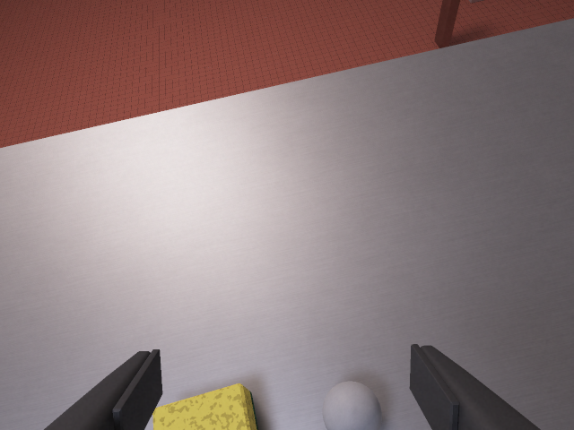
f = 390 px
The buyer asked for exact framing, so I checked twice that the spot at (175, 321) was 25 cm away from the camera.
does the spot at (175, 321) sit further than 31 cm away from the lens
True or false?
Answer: false
